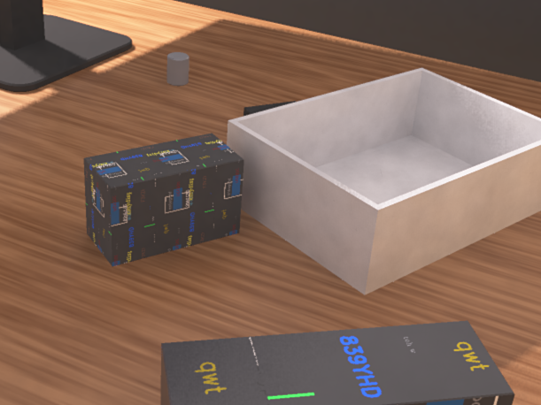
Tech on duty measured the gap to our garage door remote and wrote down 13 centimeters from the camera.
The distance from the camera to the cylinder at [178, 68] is 101 centimeters.
